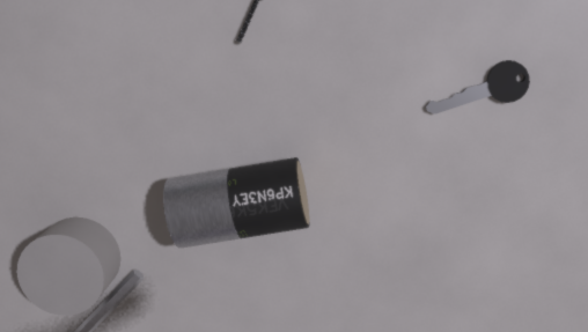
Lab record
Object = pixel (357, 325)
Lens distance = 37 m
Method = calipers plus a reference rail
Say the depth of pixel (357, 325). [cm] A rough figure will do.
About 37 centimetres, going by the photo. Is 37 m a typo?

